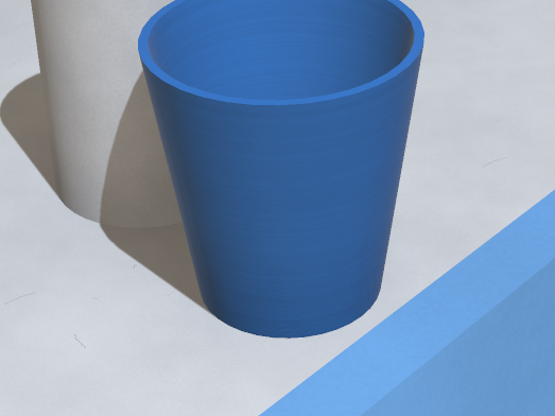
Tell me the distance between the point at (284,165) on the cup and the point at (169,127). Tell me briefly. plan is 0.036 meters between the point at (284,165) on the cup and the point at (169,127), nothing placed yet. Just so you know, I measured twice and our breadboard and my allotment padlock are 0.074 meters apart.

Roughly 0.038 meters in a straight line.

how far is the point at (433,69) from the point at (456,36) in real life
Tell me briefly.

Approximately 0.032 meters.

